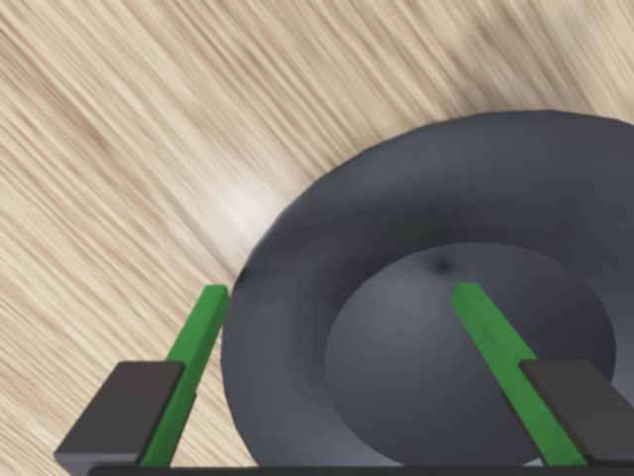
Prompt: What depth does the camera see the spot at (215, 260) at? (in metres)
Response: roughly 0.148 m

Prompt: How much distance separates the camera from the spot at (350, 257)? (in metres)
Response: roughly 0.13 m

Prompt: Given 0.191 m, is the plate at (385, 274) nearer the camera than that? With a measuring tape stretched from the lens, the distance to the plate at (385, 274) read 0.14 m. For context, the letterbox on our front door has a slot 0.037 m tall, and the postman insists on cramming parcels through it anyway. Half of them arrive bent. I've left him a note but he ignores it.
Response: yes

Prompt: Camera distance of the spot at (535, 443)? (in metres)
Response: roughly 0.077 m

